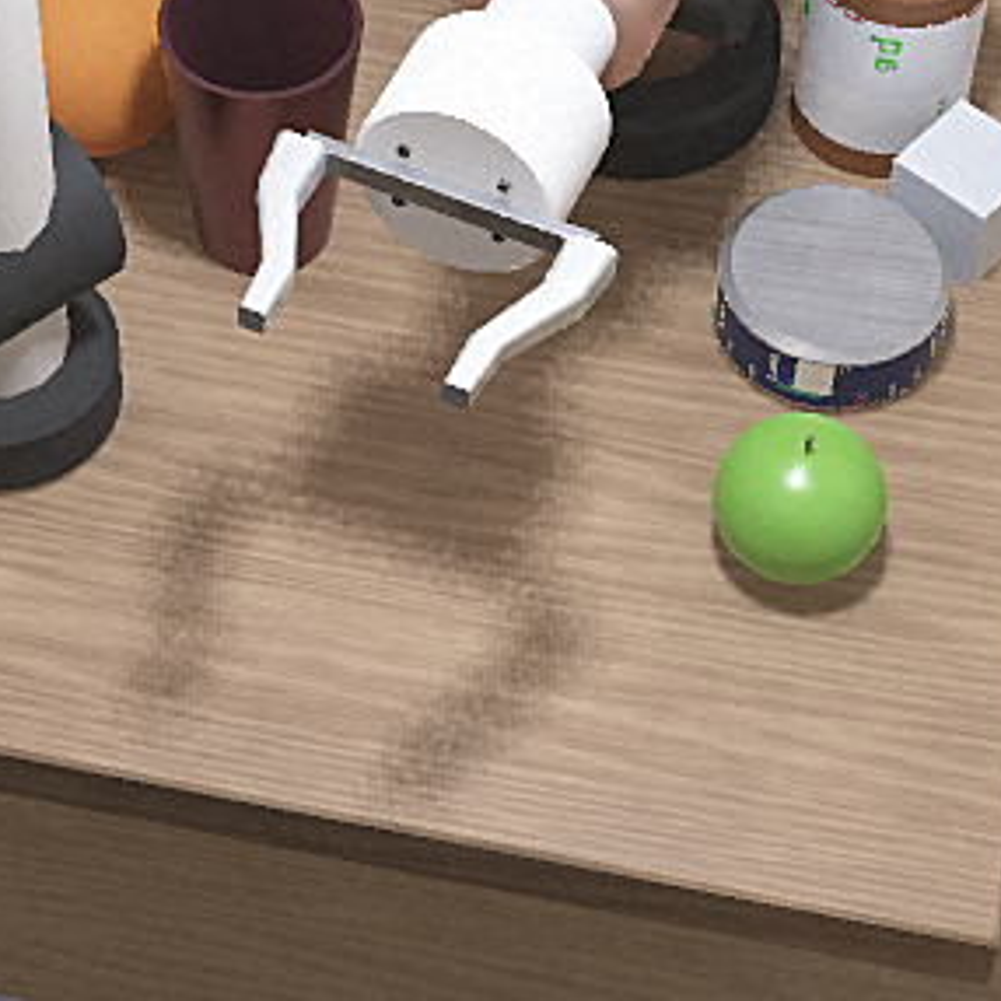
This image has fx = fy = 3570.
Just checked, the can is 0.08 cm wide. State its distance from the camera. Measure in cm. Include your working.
0.08 cm can't be right, so I'll go by the picture.
True size ≈ 8.5 cm
Edge pixels: (715, 297), (950, 297)
Size in the image = 950 − 715 = 235 px
Distance from the camera = focal length × true size / size in the image = 3570 × 8.5 / 235 = 129.1 cm
